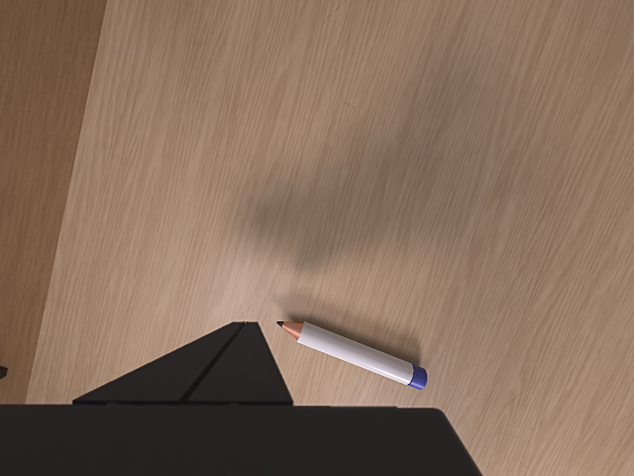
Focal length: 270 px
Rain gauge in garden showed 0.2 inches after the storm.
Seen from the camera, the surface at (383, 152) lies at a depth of 8 inches.
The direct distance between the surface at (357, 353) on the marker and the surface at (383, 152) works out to 6.1 inches.
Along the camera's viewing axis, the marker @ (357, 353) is 8.1 inches out.
